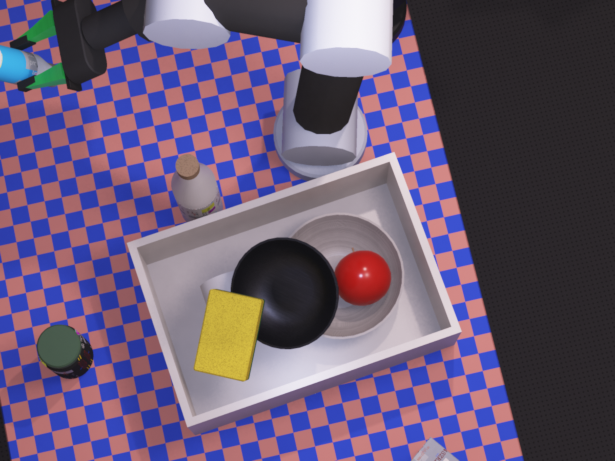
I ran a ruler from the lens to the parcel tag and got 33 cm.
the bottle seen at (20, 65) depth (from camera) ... 188 cm
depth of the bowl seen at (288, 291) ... 203 cm
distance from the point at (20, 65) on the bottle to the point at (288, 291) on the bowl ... 46 cm
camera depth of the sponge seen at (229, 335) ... 199 cm
